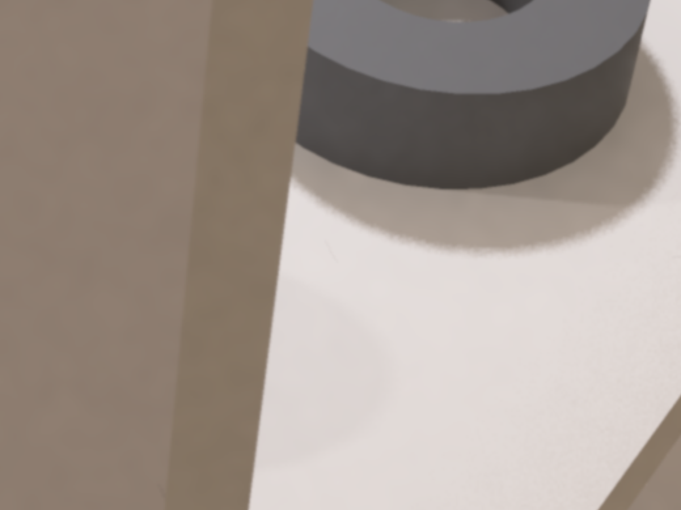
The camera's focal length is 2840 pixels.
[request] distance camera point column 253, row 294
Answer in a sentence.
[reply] Its depth is about 8.5 in.
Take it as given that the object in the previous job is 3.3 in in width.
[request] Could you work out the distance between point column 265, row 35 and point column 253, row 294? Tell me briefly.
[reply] Roughly 1.1 in in a straight line.
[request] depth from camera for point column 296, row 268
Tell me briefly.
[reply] 15.8 in from the camera.
